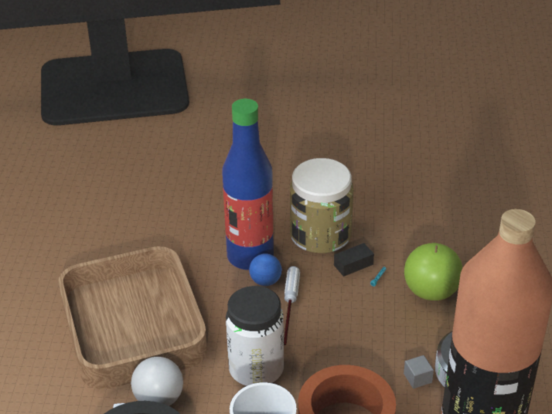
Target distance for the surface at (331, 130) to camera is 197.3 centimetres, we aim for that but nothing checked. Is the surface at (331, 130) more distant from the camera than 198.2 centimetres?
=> no
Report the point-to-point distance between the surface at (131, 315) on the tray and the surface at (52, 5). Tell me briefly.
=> They're about 51.3 centimetres apart.
